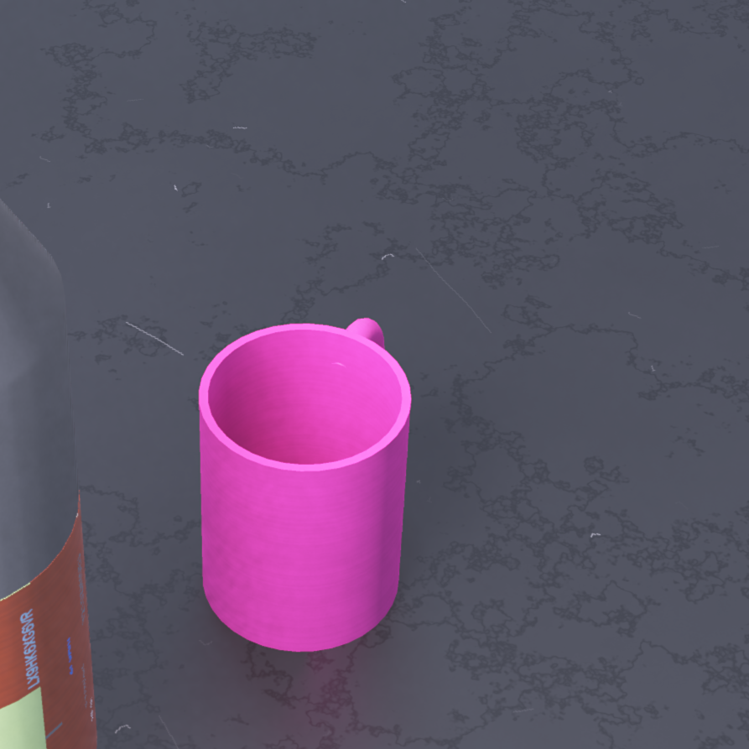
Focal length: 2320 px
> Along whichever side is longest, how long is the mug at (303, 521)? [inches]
4.6
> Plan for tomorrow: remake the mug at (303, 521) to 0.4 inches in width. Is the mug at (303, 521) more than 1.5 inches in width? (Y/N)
Y
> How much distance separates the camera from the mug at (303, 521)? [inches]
31
